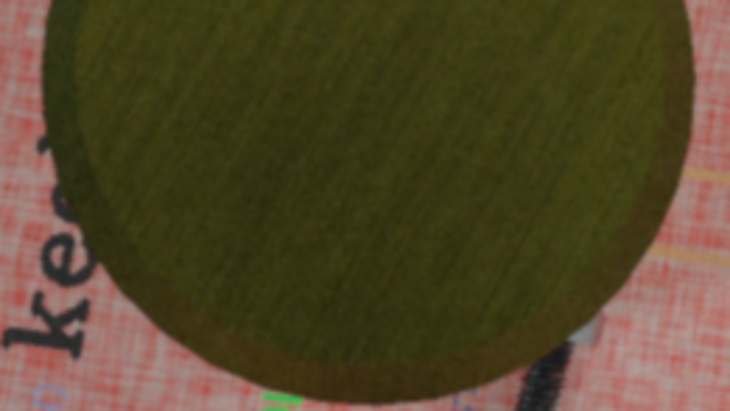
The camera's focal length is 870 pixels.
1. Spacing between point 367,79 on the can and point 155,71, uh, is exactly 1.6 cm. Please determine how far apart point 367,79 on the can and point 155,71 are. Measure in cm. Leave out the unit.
1.6
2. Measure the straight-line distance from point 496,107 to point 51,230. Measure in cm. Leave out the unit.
15.8
